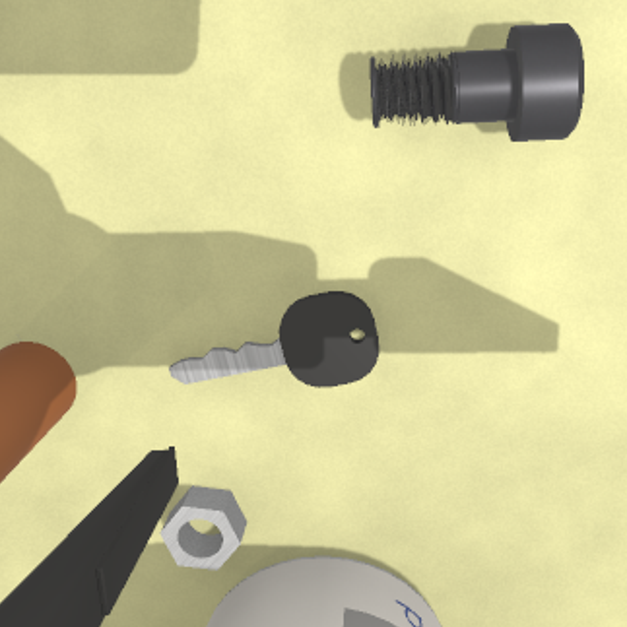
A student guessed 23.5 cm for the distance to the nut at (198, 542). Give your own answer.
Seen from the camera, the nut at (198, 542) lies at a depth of 20.6 cm.
